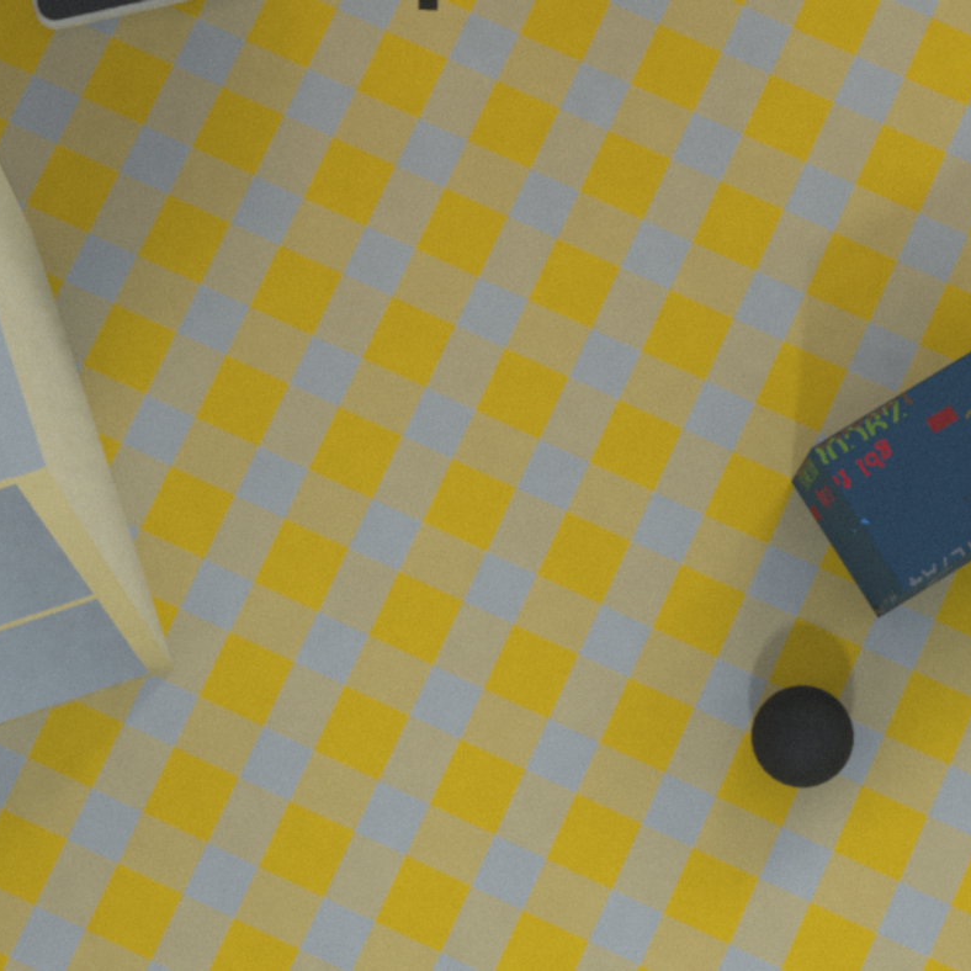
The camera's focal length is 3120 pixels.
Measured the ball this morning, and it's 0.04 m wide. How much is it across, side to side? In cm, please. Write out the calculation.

Actual size ≈ 4.0 cm, as given
There's nothing to calculate: the width is 4.0 cm.
